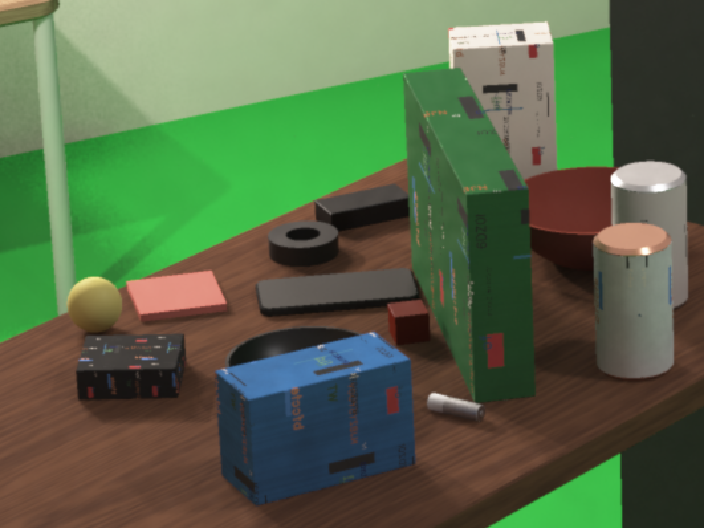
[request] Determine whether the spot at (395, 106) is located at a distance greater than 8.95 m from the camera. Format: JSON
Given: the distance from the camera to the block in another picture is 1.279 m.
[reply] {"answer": false}
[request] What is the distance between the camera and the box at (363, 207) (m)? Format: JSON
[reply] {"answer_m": 3.71}
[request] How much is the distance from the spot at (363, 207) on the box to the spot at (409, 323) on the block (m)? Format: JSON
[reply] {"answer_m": 0.28}
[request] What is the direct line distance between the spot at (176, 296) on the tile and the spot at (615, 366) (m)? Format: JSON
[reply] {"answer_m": 0.44}
